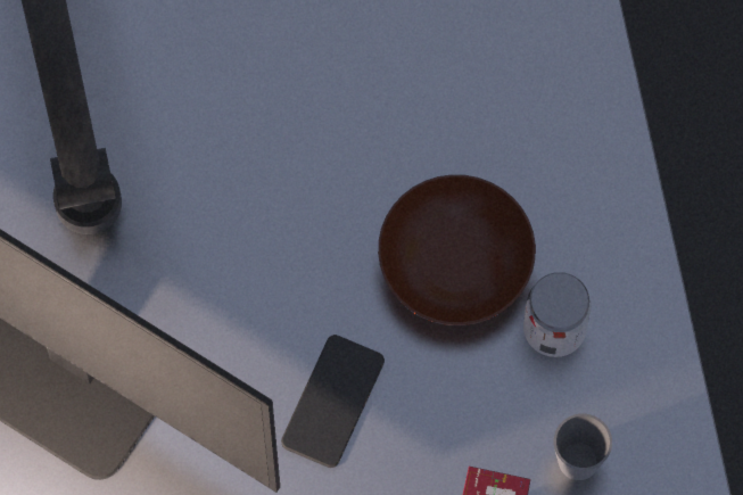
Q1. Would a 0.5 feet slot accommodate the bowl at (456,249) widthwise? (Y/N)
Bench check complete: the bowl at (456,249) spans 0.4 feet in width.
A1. Y

